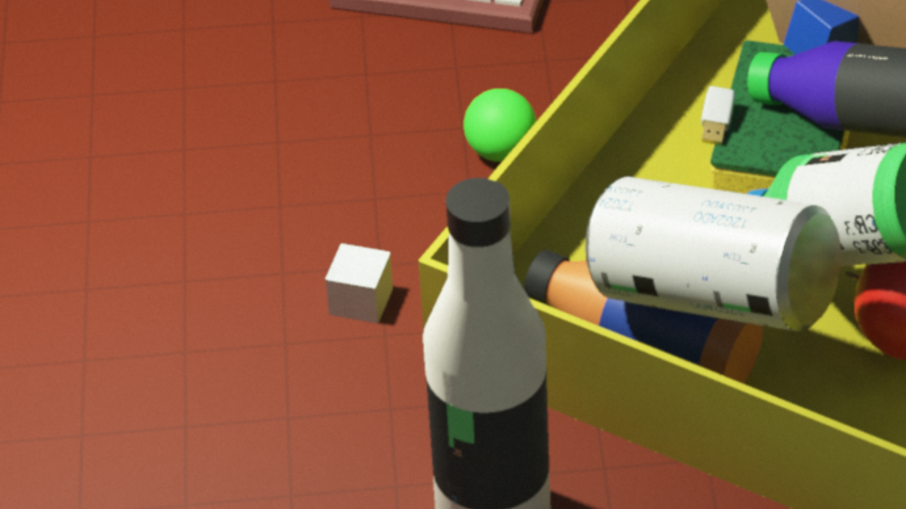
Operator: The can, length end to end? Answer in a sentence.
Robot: That's around 13 centimetres.
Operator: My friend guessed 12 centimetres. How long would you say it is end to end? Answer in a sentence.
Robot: I'd put the can at 13 centimetres.
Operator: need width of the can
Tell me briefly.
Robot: Just about 6 centimetres.
